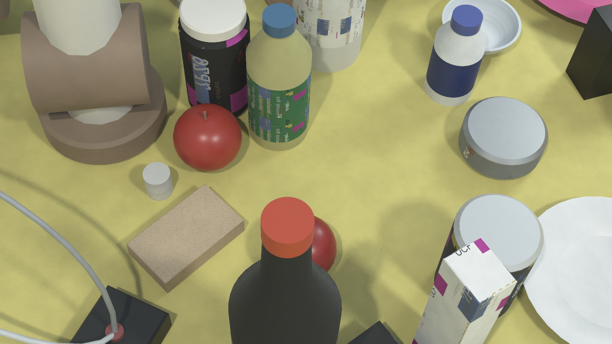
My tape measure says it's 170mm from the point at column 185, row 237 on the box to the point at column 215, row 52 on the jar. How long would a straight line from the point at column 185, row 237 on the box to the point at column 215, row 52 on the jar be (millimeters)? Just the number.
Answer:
170
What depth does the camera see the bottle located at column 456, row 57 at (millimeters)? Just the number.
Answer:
810
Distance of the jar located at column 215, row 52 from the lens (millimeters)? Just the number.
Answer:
759
